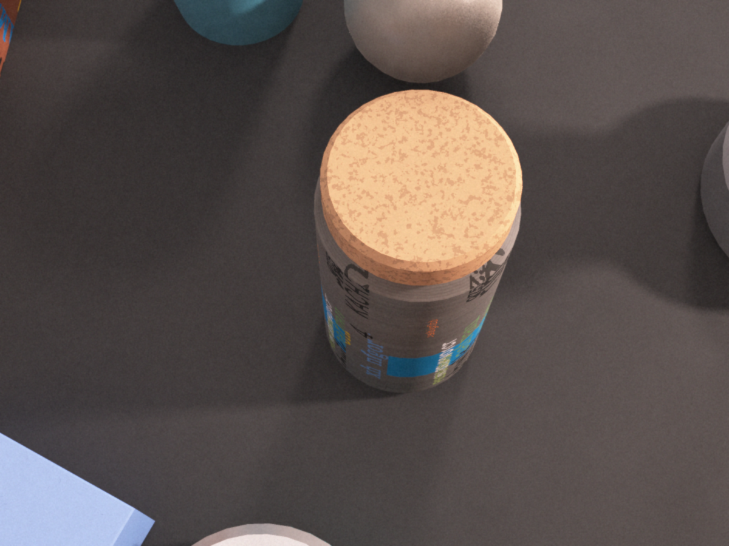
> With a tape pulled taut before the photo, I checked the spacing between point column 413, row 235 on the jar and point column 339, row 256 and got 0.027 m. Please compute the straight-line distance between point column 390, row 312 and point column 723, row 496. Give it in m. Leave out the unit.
0.169
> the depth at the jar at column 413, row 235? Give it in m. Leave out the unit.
0.266
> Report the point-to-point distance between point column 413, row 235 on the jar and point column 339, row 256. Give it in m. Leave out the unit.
0.027
